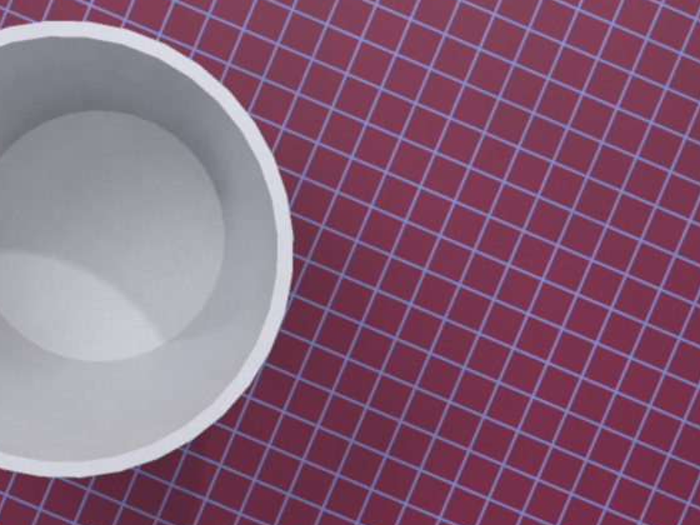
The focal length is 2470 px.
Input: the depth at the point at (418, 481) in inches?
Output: 22.3 in
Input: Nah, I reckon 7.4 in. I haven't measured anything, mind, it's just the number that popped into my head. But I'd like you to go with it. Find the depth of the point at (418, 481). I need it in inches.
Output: 22.3 in
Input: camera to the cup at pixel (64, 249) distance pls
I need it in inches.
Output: 22 in
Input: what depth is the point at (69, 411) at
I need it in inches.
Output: 20.5 in
